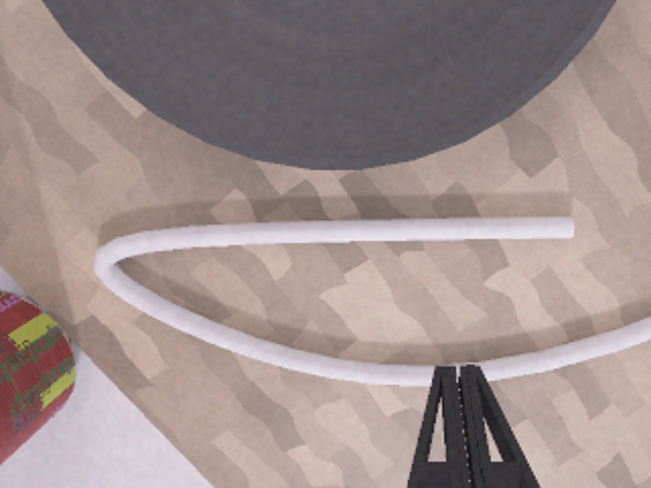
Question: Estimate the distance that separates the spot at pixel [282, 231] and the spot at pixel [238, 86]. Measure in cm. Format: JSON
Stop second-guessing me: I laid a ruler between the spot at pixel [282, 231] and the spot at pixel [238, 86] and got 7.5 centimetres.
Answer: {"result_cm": 7.5}

